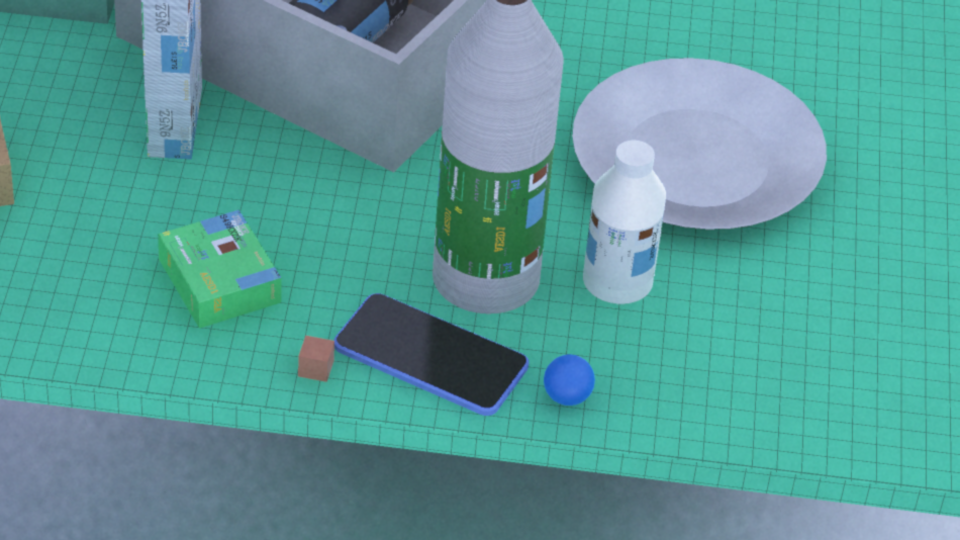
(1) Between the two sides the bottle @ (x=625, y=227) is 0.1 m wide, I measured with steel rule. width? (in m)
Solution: 0.1 m
